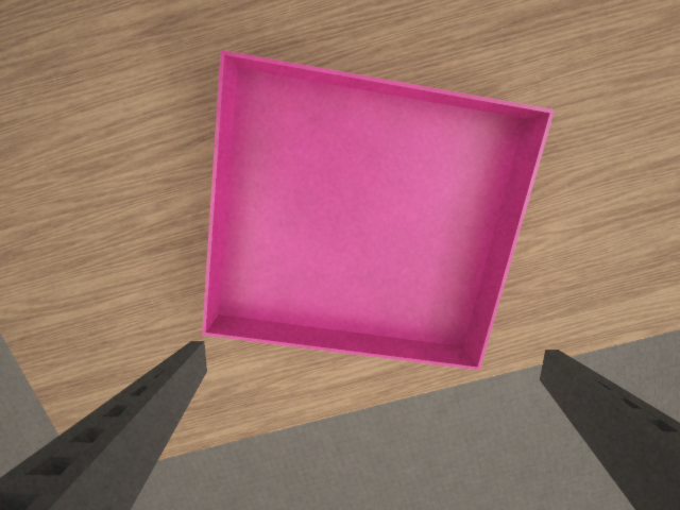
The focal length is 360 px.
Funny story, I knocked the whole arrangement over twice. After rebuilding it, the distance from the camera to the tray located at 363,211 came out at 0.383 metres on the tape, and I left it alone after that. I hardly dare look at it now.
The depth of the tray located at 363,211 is 0.383 metres.
